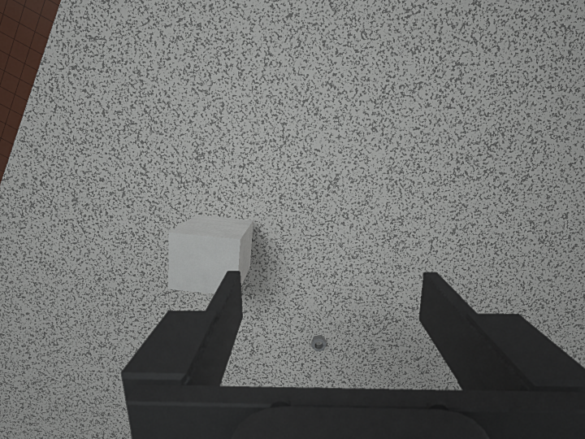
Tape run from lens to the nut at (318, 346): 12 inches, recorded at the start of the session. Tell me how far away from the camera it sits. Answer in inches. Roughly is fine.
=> Depth: 12 inches.
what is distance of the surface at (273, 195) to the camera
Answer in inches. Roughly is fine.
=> That's 11 inches.
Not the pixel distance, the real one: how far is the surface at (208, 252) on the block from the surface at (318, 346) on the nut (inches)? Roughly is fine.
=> 6 inches
